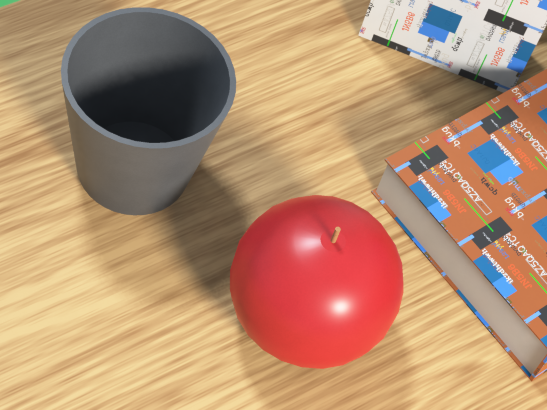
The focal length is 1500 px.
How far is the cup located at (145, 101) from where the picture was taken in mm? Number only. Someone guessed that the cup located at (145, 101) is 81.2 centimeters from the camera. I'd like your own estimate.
769
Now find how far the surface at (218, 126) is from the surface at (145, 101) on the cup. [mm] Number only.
80
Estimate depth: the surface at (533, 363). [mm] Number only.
738
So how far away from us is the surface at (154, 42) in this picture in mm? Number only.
739
